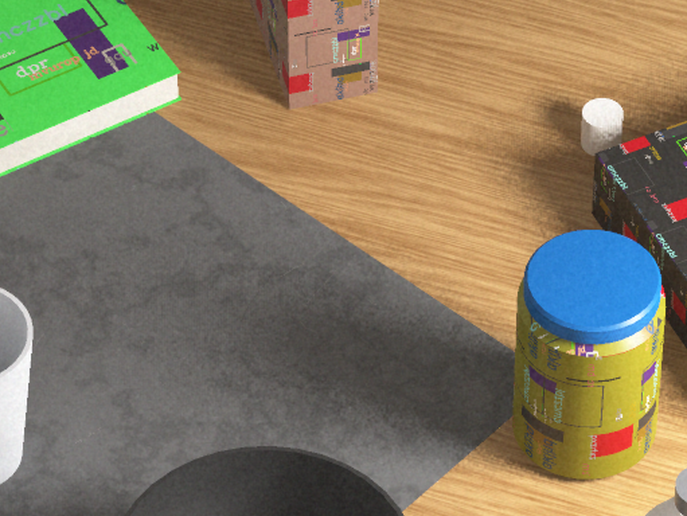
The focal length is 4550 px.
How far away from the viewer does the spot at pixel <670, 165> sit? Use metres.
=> Approx. 2.82 m
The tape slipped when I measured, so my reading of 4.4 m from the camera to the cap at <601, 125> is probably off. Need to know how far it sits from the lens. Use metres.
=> Approx. 2.89 m
